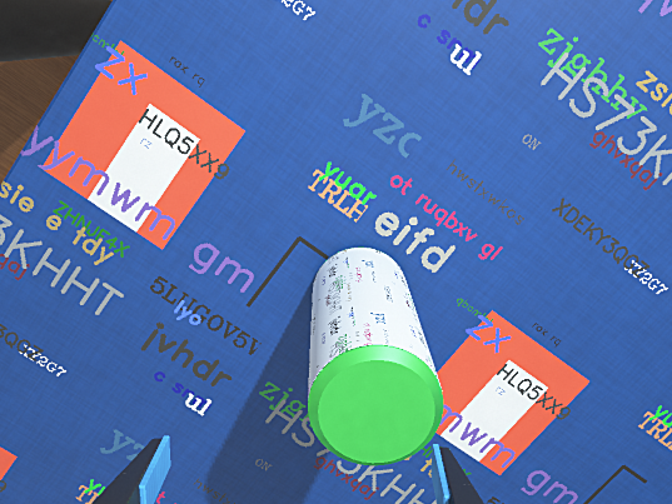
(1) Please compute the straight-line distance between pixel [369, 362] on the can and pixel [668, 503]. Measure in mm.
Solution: 294 mm
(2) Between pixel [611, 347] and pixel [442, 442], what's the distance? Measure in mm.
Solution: 115 mm
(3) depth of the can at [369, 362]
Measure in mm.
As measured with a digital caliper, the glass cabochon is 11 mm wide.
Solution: 257 mm
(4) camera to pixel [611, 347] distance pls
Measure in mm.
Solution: 405 mm
